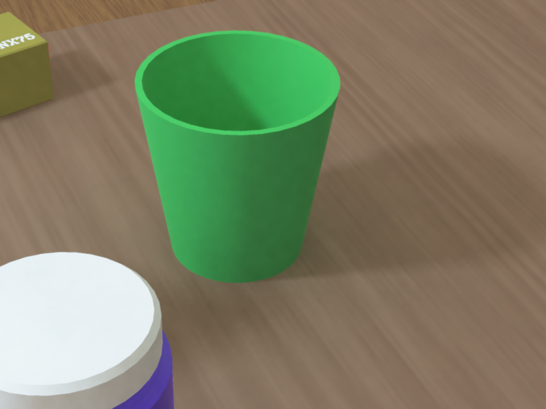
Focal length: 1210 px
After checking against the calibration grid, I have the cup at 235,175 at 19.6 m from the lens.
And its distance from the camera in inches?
It looks closer to 19.6 inches, so I'd double-check that 19.6 m.
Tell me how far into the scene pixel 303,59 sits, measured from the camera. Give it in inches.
21.4 inches
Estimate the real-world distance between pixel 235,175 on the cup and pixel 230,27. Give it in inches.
10.3 inches
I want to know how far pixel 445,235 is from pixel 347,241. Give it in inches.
1.9 inches
